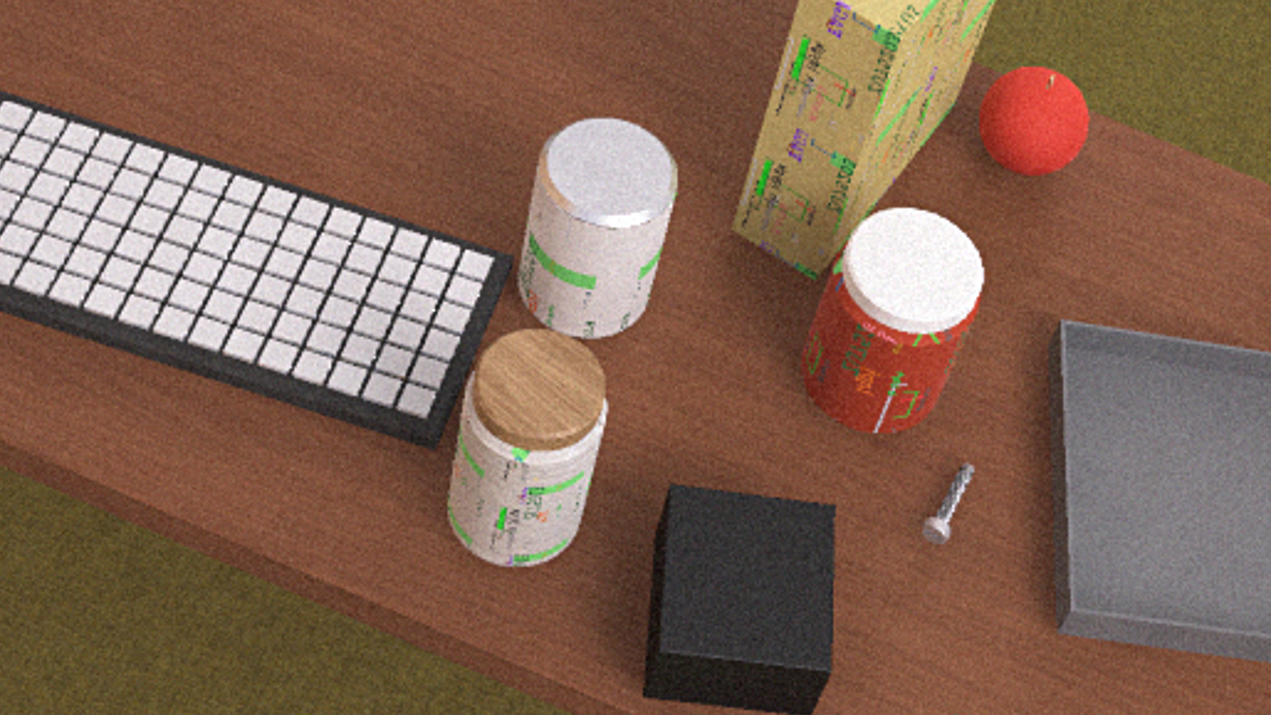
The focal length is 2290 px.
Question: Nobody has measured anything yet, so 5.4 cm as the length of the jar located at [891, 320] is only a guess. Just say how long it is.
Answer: 12.6 cm

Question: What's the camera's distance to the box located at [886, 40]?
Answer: 116.9 cm

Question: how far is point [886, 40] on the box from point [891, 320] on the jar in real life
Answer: 14.5 cm

